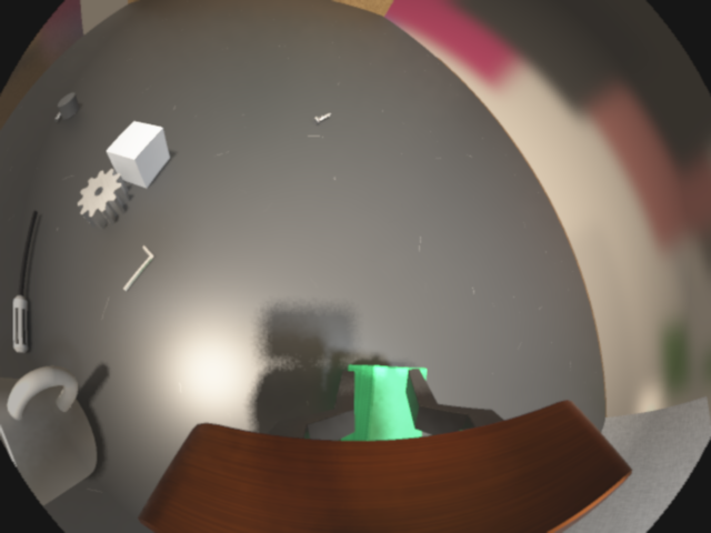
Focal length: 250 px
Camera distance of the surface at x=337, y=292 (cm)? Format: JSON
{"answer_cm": 17.1}
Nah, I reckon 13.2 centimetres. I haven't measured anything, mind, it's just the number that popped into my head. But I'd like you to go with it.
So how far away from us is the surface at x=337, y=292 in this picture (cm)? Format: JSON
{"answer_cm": 17.1}
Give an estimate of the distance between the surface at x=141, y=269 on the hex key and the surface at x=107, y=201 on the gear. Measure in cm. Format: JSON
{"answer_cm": 5.9}
